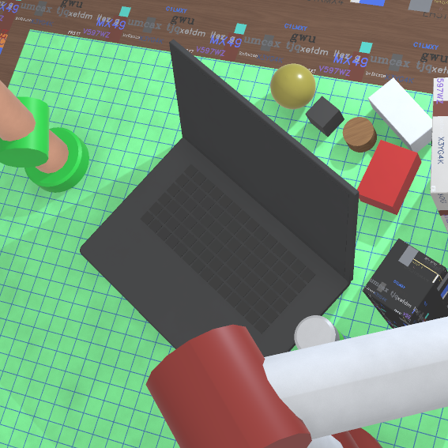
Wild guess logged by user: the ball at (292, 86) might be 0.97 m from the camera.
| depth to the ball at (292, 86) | 1.67 m |
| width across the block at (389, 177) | 0.06 m |
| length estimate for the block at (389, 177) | 0.09 m |
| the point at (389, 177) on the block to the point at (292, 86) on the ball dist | 0.19 m |
